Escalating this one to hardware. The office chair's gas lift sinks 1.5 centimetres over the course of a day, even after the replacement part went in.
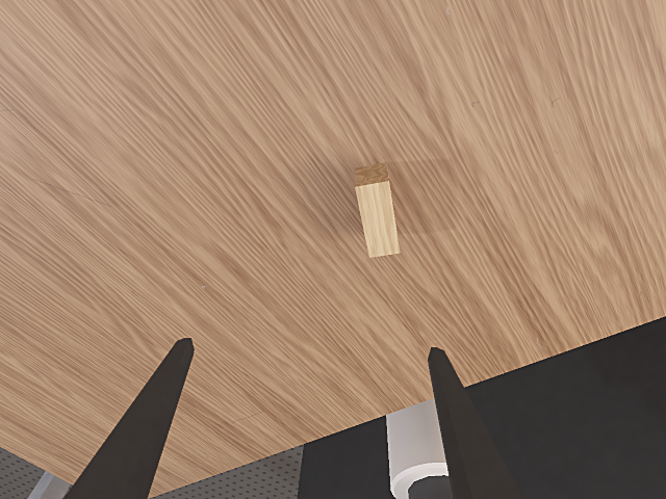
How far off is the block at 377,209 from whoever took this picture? about 20.3 centimetres
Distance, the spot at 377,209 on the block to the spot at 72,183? about 18.1 centimetres
